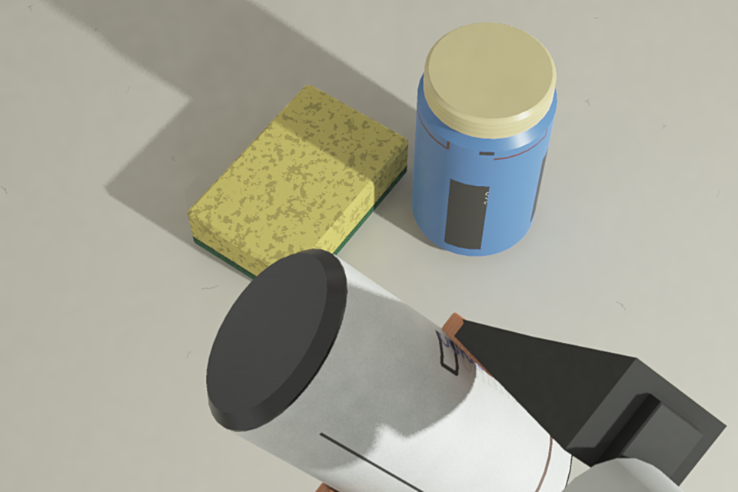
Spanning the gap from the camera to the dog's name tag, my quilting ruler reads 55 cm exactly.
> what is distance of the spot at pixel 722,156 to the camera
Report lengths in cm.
72.2
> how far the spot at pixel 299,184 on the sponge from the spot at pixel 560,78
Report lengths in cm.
18.5
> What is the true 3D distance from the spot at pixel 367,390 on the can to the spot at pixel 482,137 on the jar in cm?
23.4
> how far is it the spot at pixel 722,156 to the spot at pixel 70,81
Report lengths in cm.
38.8
